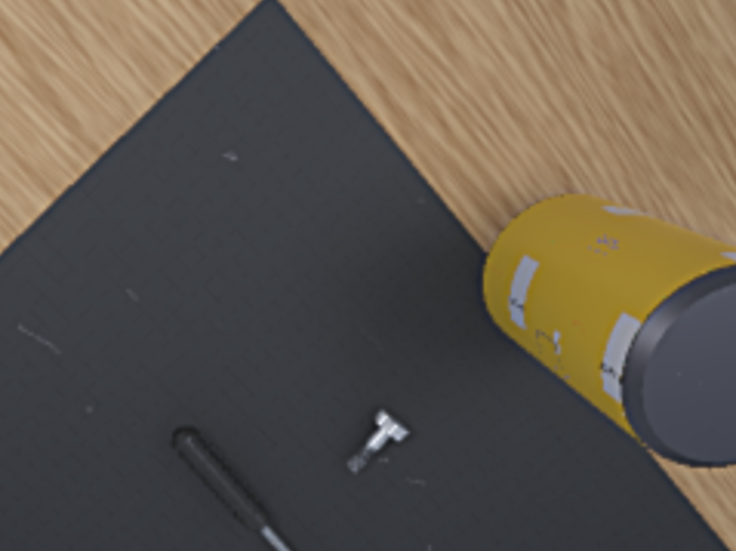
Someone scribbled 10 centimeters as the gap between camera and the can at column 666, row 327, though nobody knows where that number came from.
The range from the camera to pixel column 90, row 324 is 37 centimeters.
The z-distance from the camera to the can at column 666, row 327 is 29.2 centimeters.
